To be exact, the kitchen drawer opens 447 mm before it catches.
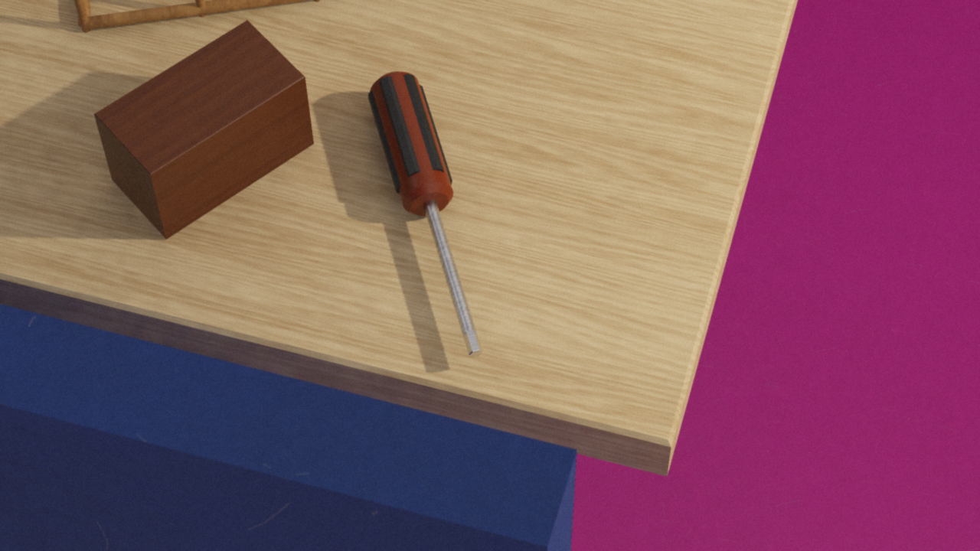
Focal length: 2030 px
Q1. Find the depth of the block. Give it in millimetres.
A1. ~871 mm

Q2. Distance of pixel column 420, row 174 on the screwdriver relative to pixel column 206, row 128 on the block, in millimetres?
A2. ~95 mm

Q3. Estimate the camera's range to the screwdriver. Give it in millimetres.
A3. ~888 mm

